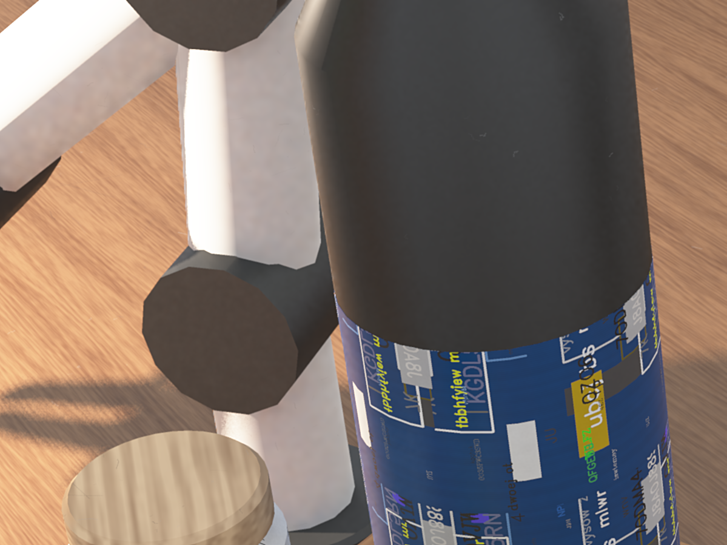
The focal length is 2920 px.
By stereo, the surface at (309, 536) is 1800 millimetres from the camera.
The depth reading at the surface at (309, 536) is 1800 millimetres.
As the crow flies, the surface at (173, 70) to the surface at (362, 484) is 738 millimetres.
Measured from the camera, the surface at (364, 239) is 774 millimetres away.
